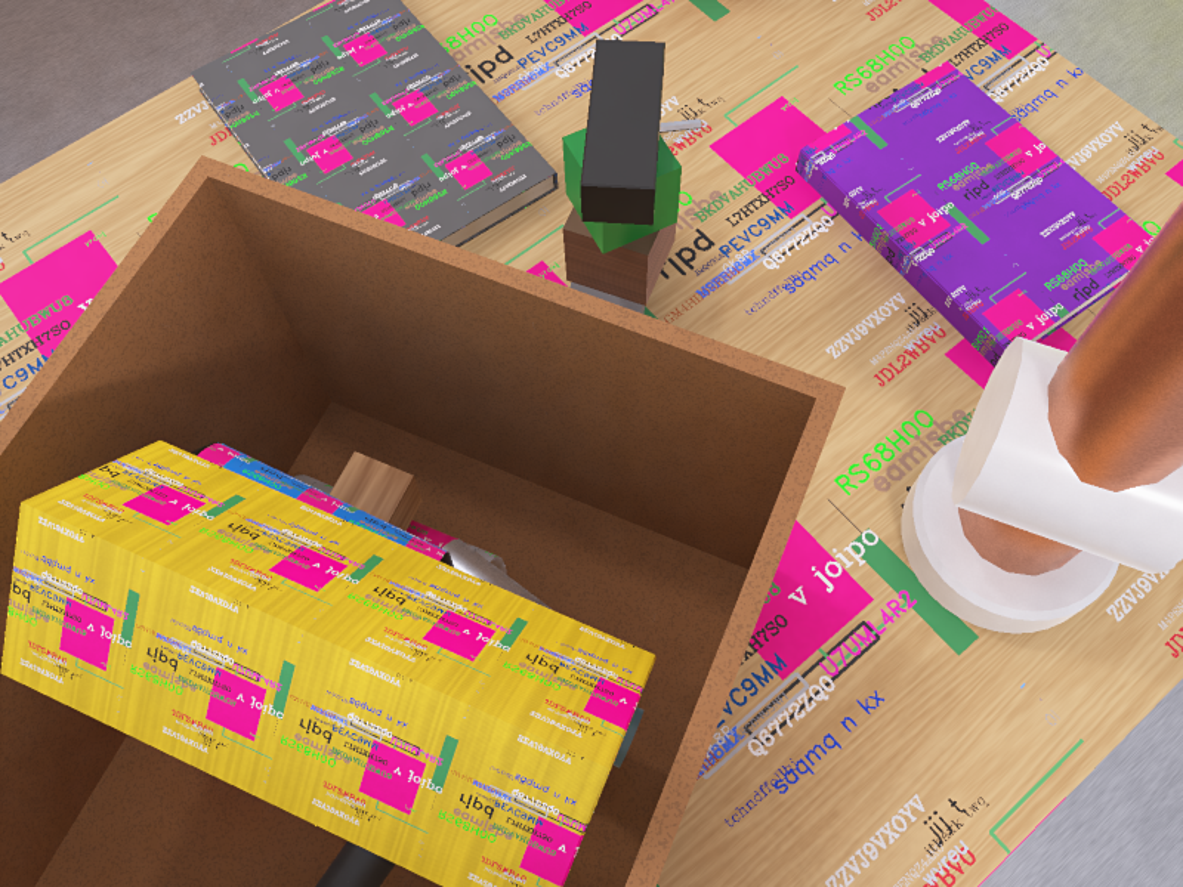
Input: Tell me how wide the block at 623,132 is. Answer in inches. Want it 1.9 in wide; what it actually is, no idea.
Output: About 1.5 in
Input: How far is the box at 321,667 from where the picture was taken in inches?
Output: About 13 in
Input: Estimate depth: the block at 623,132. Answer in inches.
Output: About 21.1 in
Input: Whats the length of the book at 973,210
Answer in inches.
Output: About 8 in
